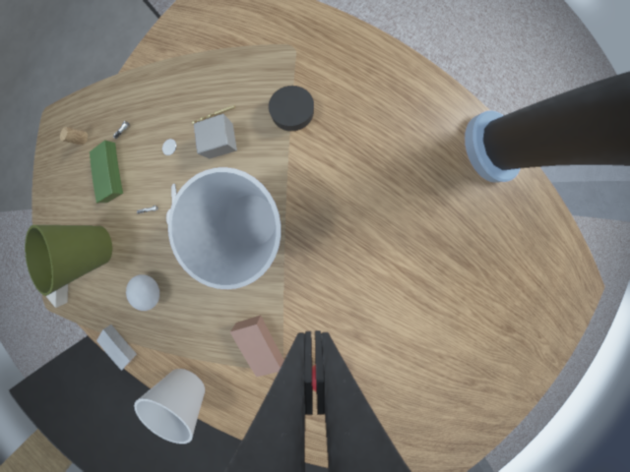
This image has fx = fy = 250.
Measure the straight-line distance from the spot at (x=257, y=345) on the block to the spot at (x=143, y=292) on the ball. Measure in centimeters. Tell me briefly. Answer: It's about 14 cm.
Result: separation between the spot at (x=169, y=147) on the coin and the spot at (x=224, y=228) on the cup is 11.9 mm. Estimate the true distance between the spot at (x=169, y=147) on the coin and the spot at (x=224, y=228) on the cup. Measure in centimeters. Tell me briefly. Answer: About 11.9 cm, going by the photo. Is 11.9 mm a typo?
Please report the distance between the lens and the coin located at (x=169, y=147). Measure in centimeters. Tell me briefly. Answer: Depth: 23.6 cm.
